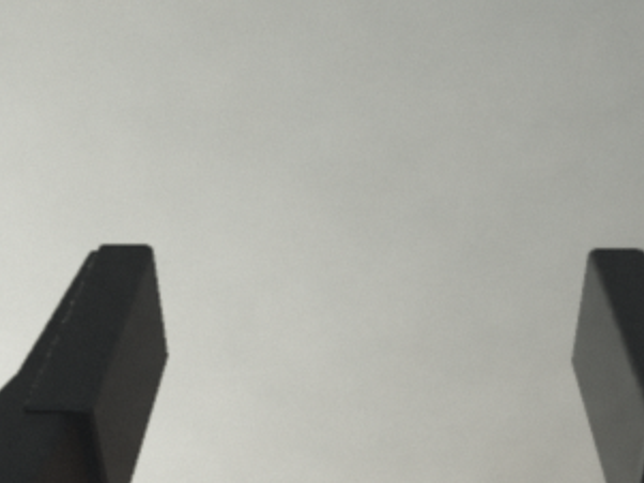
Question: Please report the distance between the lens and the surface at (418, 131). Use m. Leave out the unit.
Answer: 0.356

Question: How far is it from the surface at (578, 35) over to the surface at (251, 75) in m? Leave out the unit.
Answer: 0.131

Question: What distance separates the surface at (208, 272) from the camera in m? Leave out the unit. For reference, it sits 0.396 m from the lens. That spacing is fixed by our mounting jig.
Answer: 0.396

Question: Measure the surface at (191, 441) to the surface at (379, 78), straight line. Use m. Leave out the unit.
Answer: 0.22

